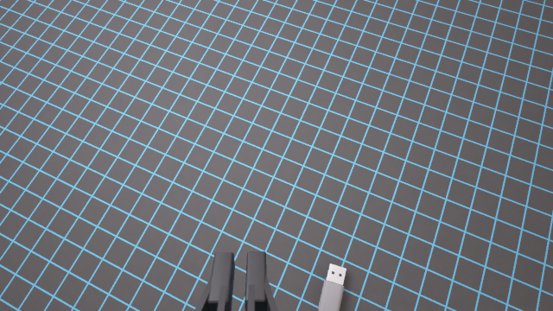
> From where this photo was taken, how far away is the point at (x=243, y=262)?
~239 mm.
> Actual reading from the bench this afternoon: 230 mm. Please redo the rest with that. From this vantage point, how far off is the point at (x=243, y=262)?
230 mm.
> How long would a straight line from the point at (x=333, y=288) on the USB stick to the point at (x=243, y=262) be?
~66 mm.
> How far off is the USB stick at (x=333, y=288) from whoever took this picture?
~212 mm.
